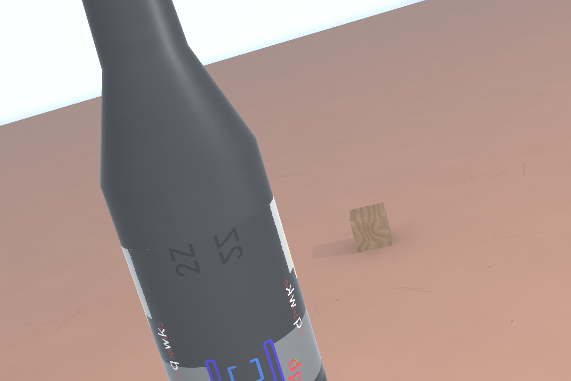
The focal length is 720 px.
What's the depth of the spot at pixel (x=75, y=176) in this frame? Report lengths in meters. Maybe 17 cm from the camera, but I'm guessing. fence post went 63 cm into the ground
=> approx. 1.248 m
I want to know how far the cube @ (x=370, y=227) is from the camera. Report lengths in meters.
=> approx. 0.514 m
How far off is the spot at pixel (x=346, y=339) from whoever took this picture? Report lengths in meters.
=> approx. 0.398 m
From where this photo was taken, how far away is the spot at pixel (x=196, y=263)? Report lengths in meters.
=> approx. 0.248 m
